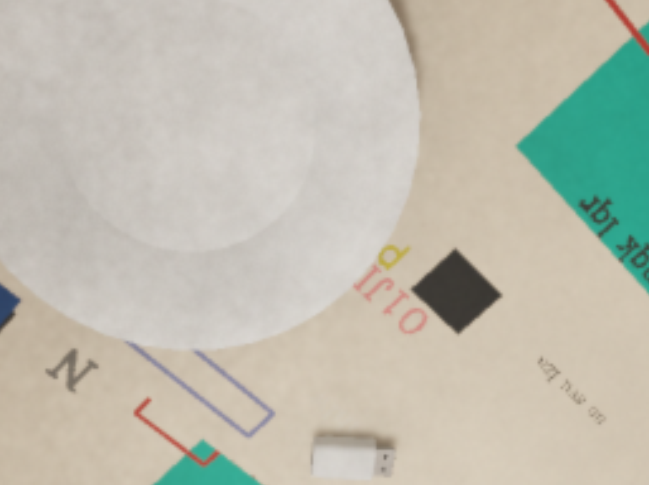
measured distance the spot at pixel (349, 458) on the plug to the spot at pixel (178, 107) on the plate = 16 cm.
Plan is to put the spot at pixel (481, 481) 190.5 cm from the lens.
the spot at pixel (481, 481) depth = 35.1 cm.
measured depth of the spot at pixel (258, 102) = 28.7 cm.
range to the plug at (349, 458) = 33 cm.
